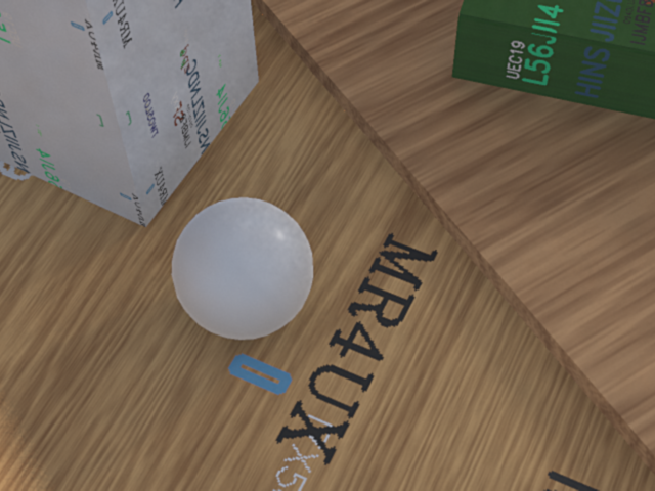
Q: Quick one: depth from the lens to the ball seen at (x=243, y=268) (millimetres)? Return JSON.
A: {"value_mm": 296}
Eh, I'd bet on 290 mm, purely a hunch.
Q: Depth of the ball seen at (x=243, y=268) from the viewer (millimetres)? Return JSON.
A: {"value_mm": 296}
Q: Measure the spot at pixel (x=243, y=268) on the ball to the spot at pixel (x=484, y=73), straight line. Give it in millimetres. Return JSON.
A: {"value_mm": 119}
